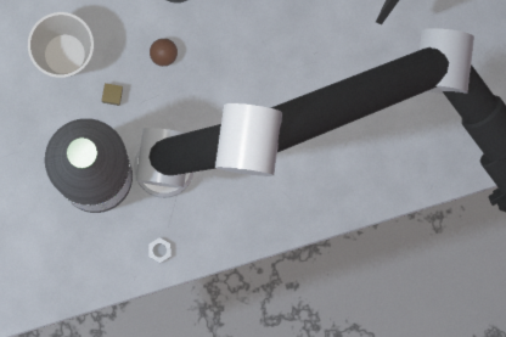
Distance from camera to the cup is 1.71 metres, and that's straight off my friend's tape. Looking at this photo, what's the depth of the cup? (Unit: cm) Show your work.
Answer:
Distance = 171.0 cm, as given
No estimate is needed, so the answer is 171.0 cm.
